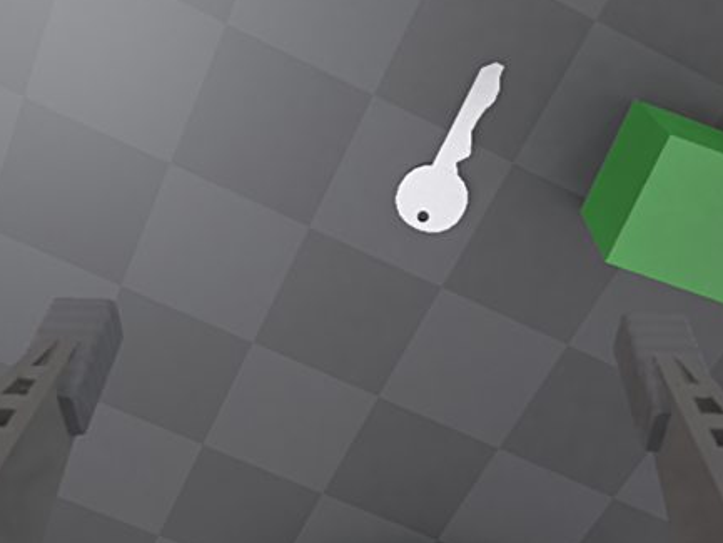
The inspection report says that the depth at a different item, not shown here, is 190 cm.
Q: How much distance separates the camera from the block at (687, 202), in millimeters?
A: 207
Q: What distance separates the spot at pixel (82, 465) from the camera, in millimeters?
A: 299
